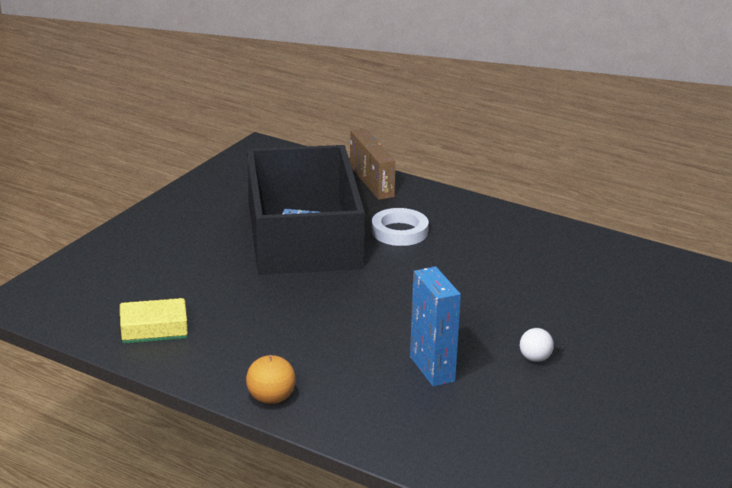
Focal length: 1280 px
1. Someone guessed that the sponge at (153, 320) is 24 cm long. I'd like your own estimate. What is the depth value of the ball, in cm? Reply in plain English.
Approximately 213 cm.
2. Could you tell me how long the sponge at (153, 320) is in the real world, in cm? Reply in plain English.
Somewhere around 11 cm.
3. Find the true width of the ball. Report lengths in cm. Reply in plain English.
roughly 5 cm
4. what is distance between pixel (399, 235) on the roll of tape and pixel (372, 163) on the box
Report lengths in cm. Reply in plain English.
Roughly 24 cm in a straight line.
